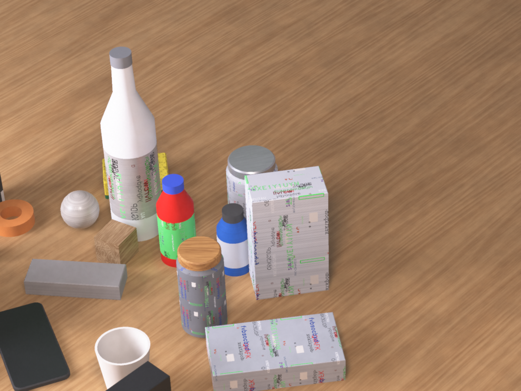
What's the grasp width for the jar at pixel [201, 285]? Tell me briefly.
Something like 0.2 ft.
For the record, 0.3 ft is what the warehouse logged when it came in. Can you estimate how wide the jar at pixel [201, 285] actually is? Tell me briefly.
0.3 ft
